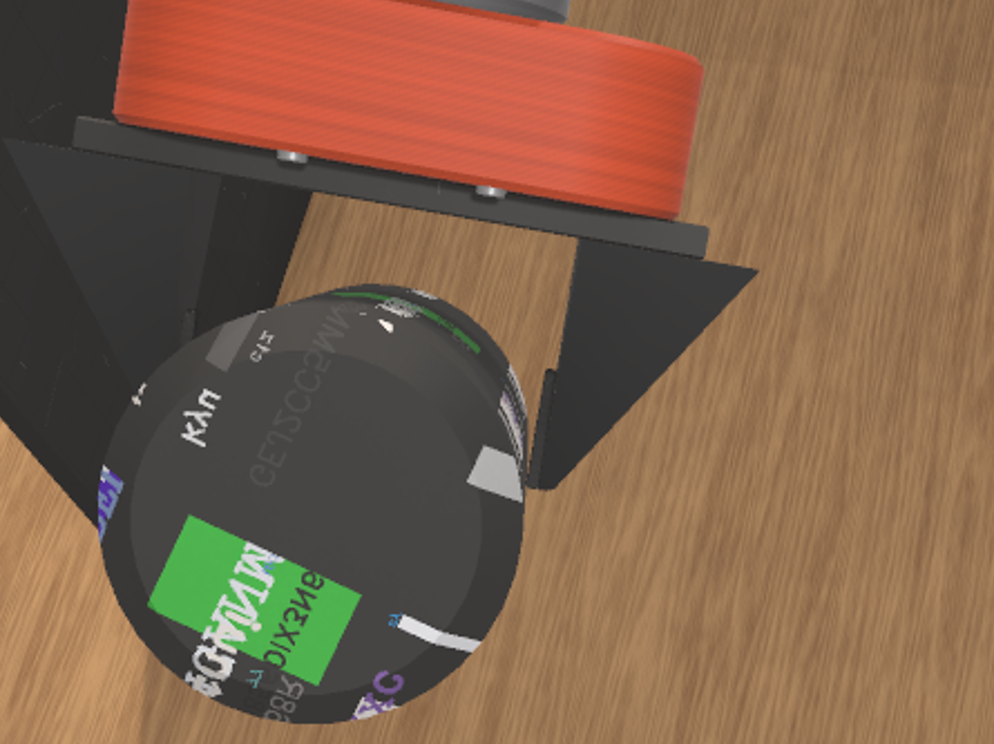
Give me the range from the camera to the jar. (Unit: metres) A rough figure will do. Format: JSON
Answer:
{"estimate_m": 0.28}
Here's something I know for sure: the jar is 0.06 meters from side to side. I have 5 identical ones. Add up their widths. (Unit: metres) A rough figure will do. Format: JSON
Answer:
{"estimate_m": 0.3}
